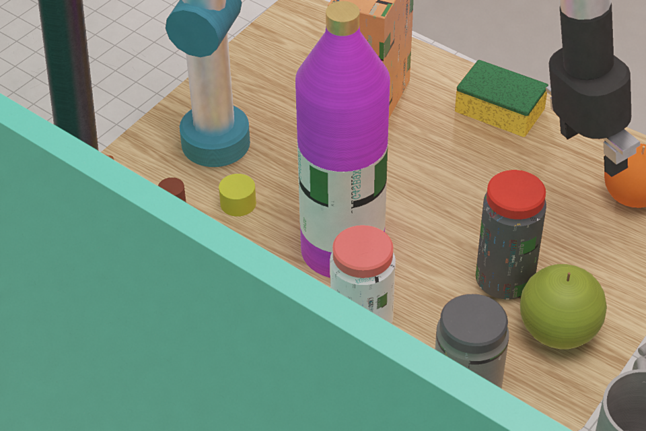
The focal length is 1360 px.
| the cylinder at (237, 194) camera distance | 144 centimeters |
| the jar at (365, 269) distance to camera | 126 centimeters |
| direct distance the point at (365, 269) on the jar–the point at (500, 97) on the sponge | 36 centimeters |
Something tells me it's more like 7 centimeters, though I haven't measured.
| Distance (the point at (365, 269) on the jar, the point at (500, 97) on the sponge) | 36 centimeters |
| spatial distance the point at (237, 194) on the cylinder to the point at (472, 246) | 25 centimeters |
